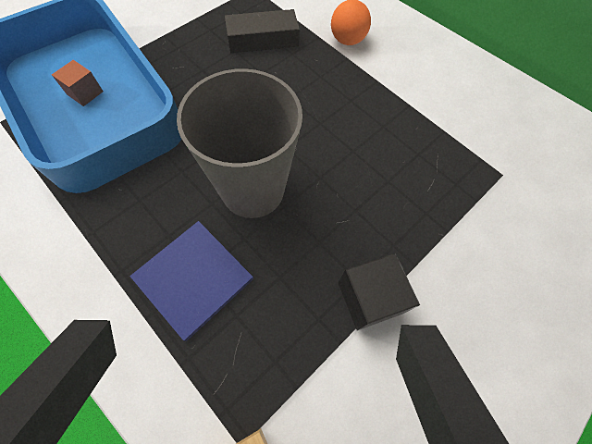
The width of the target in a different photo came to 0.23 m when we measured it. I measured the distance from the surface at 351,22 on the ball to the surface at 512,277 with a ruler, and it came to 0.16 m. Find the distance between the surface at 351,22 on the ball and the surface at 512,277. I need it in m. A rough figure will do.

0.16

